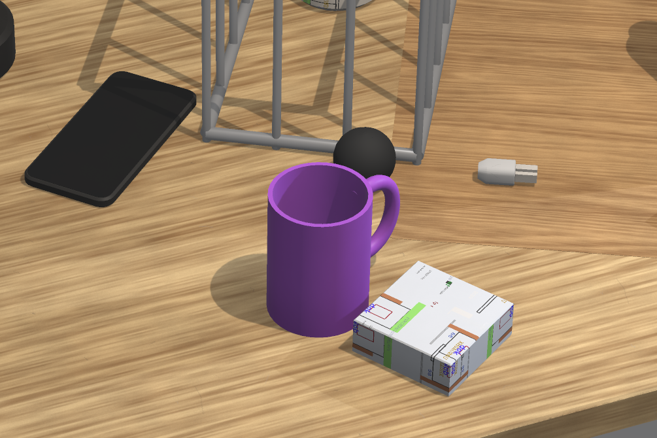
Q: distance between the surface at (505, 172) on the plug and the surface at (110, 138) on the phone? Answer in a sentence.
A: Taking depth into account, the surface at (505, 172) on the plug and the surface at (110, 138) on the phone are 0.9 ft apart.
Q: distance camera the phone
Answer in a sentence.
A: The camera depth at the phone is 6.7 ft.
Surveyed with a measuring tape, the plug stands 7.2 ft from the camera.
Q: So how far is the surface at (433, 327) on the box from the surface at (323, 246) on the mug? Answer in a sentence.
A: Measured in 3D, the distance from the surface at (433, 327) on the box to the surface at (323, 246) on the mug is 0.3 ft.
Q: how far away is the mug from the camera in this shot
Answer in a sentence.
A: The range from the camera to the mug is 6.6 ft.
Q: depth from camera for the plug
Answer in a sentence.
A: Along the camera's viewing axis, the plug is 7.2 ft out.
